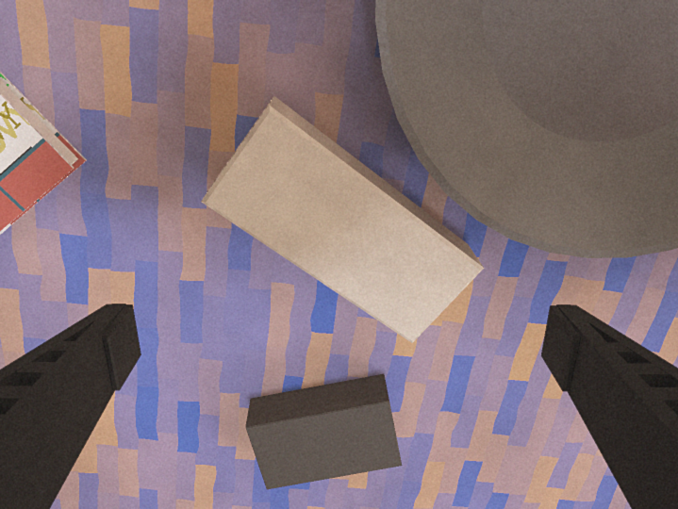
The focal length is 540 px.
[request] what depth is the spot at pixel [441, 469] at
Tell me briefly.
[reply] It's roughly 25.6 cm from the lens.
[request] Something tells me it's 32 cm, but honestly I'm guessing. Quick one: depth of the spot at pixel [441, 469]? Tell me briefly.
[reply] 25.6 cm, roughly.
